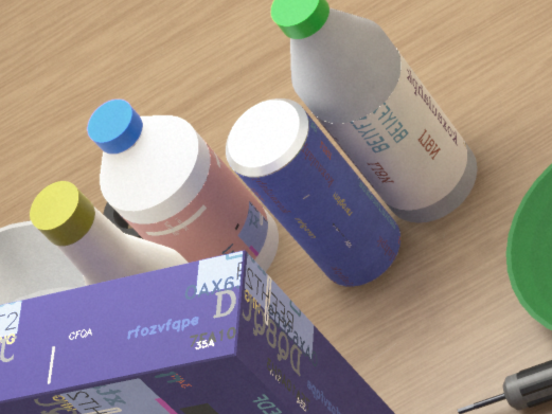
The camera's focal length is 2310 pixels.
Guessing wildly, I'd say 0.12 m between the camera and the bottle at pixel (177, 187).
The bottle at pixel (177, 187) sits 1.36 m from the camera.
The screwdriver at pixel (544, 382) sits 1.27 m from the camera.
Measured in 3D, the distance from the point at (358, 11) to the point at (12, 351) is 0.53 m.
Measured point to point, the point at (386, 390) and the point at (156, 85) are 0.33 m apart.
